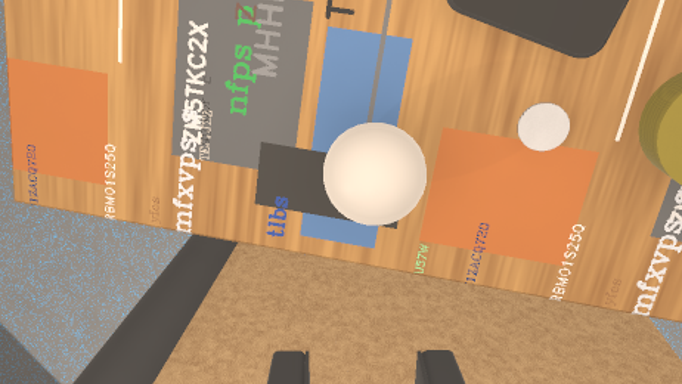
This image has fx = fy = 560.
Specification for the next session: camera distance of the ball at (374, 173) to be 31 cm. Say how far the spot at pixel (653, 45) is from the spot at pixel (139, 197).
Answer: Roughly 25.5 cm in a straight line.
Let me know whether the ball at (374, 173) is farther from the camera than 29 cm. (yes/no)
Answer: No.
